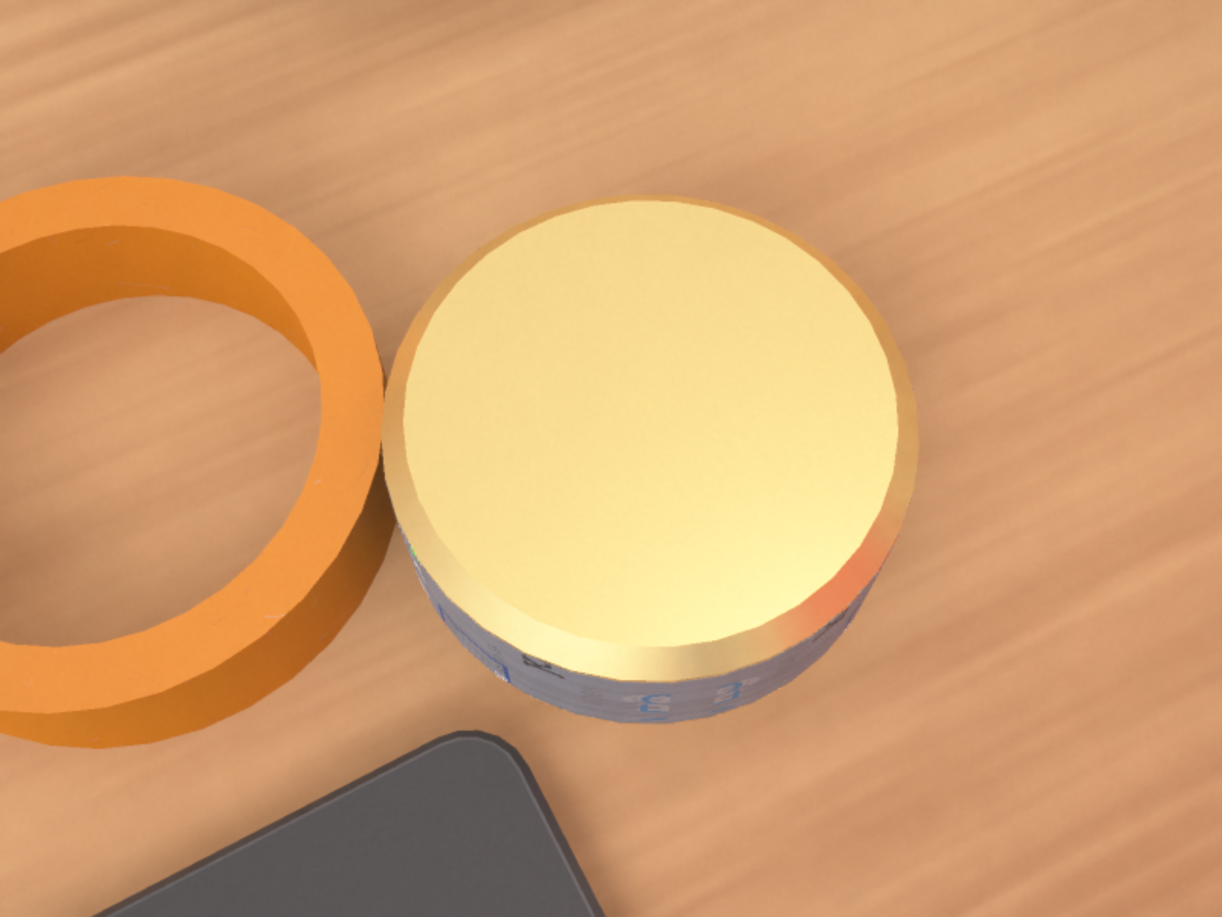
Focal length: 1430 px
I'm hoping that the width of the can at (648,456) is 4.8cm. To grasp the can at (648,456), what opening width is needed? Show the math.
Depth: about 22.3 cm
Opposite edges: (406, 332), (876, 576)
Size in pixels = sqrt((876 - 406)^2 + (576 - 332)^2) = 530 px
Actual size = depth * size in pixels / focal length = 22.3 * 530 / 1430 = 8.3 cm
